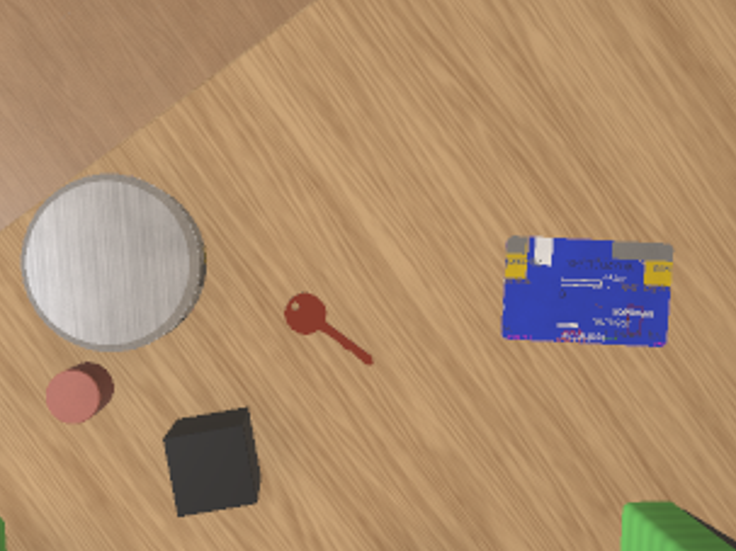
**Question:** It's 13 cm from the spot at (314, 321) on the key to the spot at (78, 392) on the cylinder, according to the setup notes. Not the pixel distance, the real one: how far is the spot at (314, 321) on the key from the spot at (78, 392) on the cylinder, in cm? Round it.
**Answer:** 13 cm

